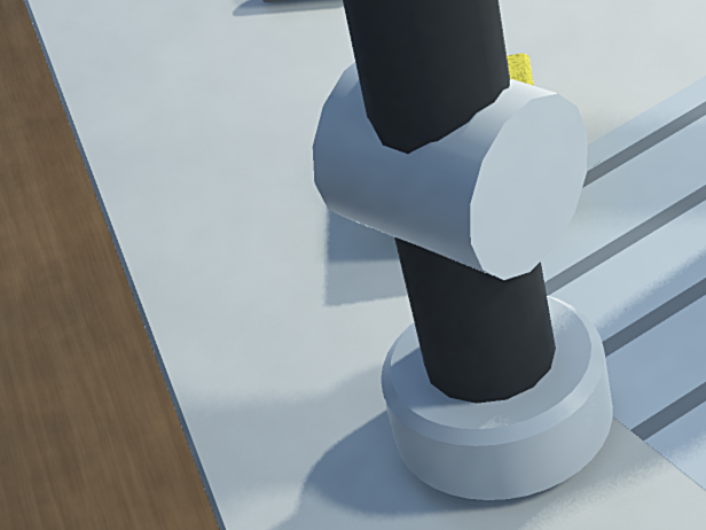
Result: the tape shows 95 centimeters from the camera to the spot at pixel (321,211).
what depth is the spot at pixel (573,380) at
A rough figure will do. 76 centimeters
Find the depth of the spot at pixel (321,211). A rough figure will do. 95 centimeters
